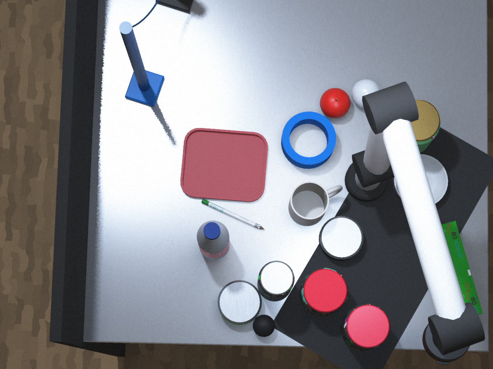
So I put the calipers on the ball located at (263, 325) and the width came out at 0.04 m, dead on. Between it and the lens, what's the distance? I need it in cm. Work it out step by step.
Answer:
Physical size = 4.0 cm (your figure)
Opposite edges: (252, 325), (274, 325)
Apparent size = 274 - 252 = 22 px
Focal length ~ 1270 px
Depth = focal length * physical size / apparent size = 1270 * 4.0 / 22 = 230.9 cm
